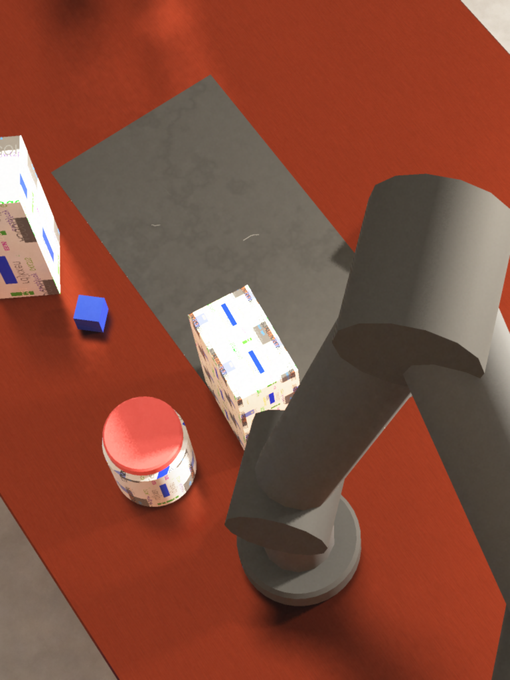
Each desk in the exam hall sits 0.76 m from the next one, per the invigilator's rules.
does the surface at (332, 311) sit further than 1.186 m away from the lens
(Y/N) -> Y
